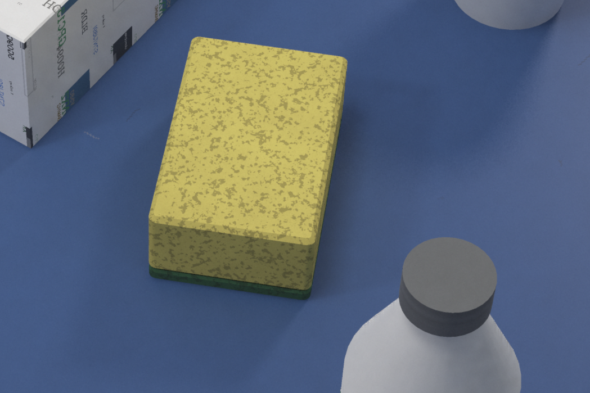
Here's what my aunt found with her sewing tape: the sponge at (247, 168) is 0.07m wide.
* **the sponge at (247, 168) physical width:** 0.07m
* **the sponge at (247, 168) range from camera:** 0.902m
